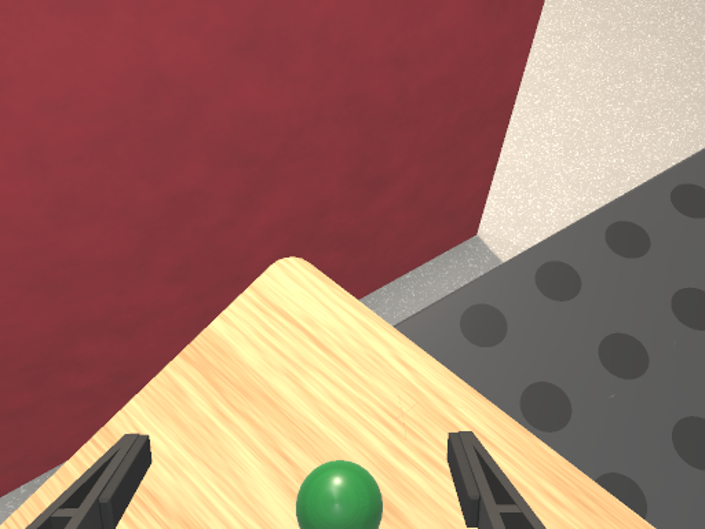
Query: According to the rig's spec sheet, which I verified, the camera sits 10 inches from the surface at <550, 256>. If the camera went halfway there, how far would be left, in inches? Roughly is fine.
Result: 5
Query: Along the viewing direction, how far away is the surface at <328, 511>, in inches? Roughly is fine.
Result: 7
